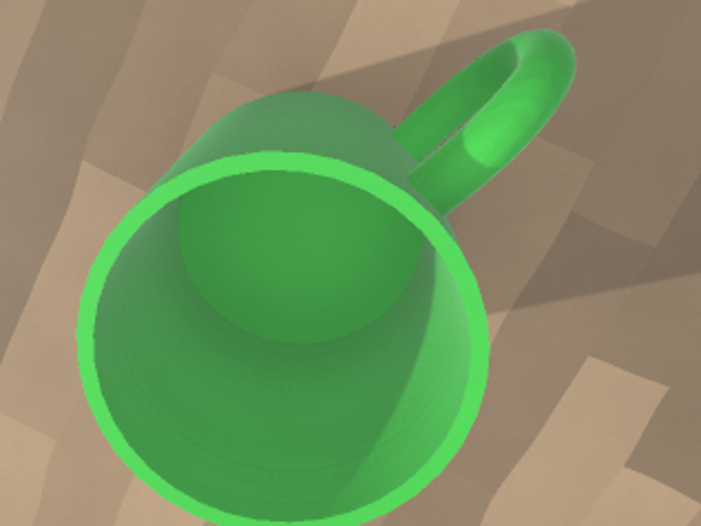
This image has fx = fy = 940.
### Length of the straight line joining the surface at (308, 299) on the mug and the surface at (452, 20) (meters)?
That's roughly 0.079m.

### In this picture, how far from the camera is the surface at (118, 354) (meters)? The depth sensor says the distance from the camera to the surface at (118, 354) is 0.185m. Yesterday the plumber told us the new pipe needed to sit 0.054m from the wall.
You said it's 0.185m.

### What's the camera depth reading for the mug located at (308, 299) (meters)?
Depth: 0.267m.

